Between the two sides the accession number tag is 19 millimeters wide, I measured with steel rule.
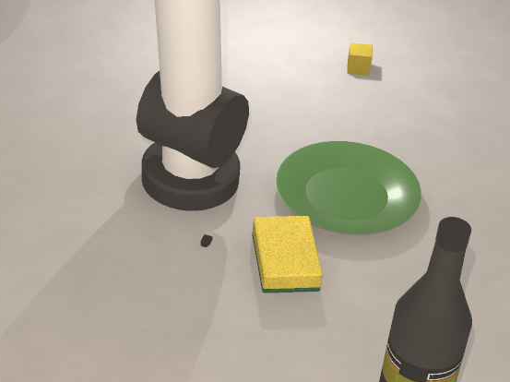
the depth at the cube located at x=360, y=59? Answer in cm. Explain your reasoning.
True size ≈ 3.5 cm
Edges: (348, 57), (371, 60)
Size in the image = sqrt((371 - 348)^2 + (60 - 57)^2) = 23 px
Focal length ≈ 1160 px
Depth = focal length * true size / size in the image = 1160 * 3.5 / 23 = 176.5 cm
